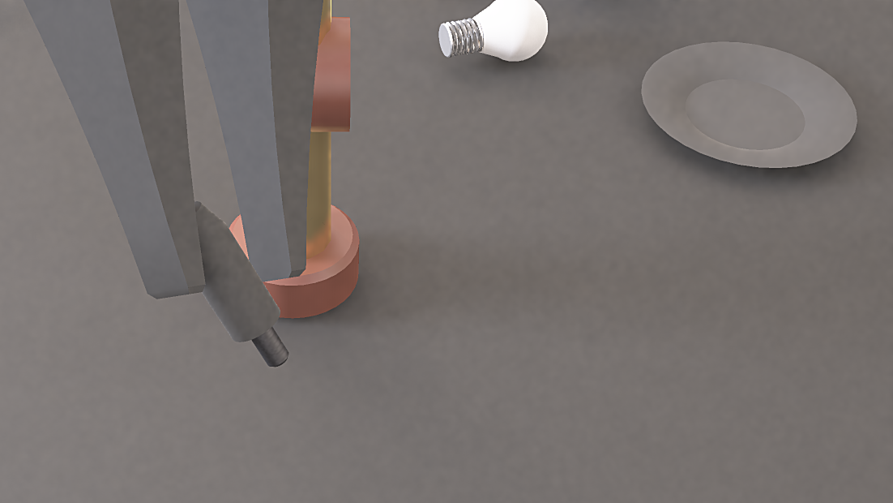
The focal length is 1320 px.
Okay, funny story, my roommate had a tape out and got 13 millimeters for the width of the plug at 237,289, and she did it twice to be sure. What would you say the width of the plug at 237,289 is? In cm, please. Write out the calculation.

Real span ≈ 1.3 cm (your figure)
Answer: 1.3 cm
